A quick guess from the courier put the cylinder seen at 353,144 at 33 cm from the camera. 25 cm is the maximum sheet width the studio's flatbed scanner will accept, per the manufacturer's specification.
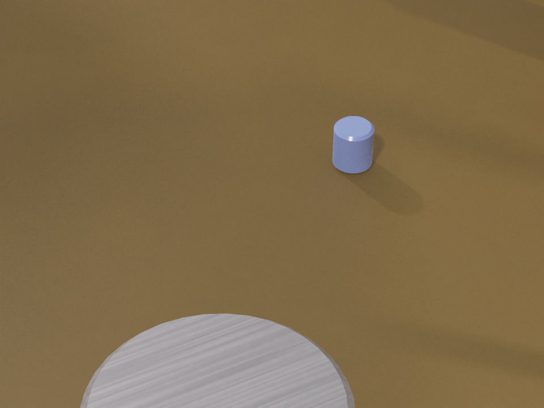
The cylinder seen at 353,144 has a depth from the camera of 60.5 cm.
